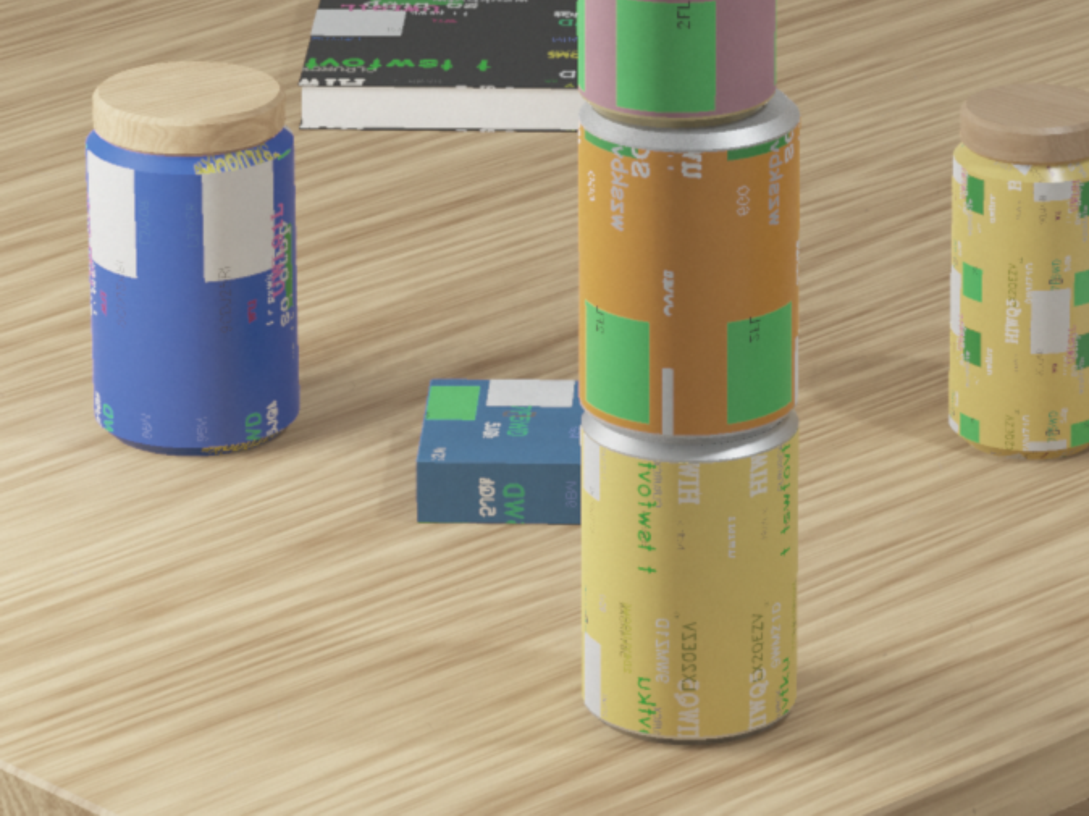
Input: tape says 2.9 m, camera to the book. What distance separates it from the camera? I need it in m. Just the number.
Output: 2.9
